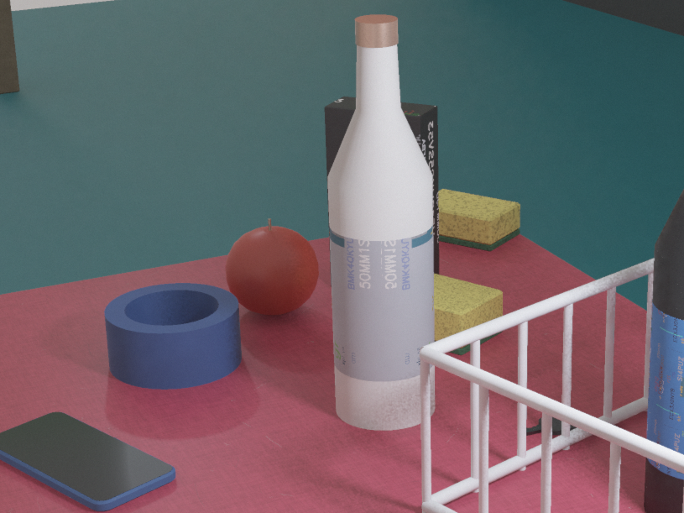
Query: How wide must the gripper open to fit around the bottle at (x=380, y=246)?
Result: Roughly 74 mm.
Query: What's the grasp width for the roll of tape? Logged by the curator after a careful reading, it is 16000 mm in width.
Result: It looks closer to 105 mm, so I'd double-check that 16000 mm.
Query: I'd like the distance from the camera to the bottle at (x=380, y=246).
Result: Roughly 1158 mm.
